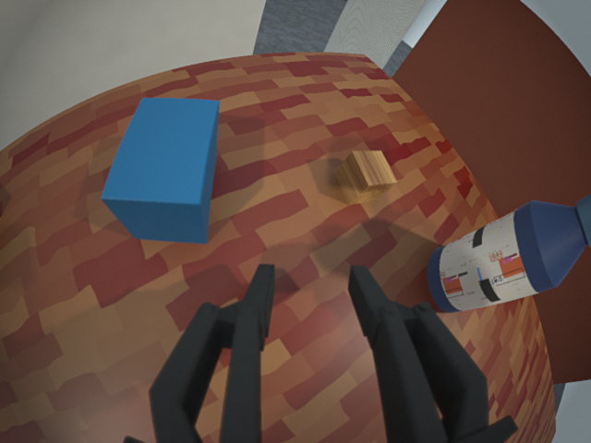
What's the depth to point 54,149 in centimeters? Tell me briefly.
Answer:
The distance from the camera to point 54,149 is 12.2 centimetres.
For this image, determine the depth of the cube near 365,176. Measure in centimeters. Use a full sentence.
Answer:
Measured from the camera, the cube near 365,176 is 15.8 centimetres away.
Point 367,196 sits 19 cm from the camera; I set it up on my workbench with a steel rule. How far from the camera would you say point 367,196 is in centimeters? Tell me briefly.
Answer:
The camera sees point 367,196 at a depth of 19 centimetres.
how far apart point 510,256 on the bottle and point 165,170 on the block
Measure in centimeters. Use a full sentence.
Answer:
The 3D distance between point 510,256 on the bottle and point 165,170 on the block comes to 21.2 centimetres.
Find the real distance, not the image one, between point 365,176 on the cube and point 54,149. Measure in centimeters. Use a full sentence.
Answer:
The 3D distance between point 365,176 on the cube and point 54,149 comes to 27.7 centimetres.
